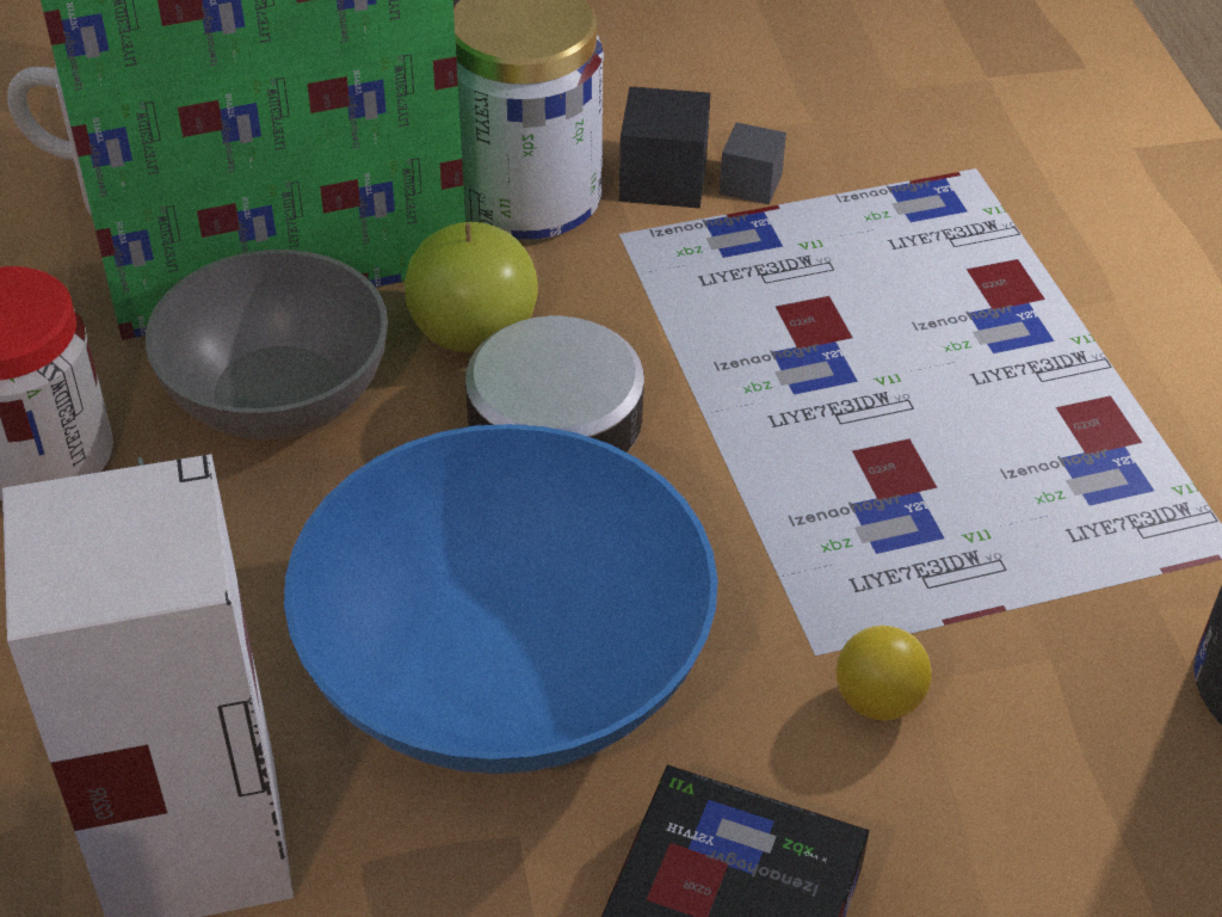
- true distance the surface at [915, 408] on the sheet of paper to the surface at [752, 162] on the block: 0.179 metres
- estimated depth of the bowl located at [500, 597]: 0.844 metres
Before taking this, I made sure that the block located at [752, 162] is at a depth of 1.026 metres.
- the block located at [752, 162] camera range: 1.026 metres
